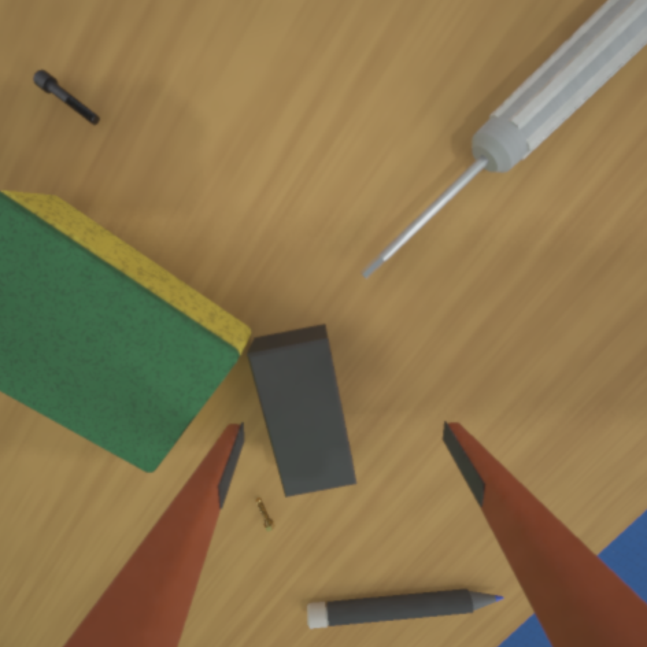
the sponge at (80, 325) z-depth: 0.11 metres.
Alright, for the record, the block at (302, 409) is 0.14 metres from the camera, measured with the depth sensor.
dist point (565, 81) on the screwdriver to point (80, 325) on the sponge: 0.18 metres.
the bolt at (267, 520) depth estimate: 0.18 metres.
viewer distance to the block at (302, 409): 0.14 metres.
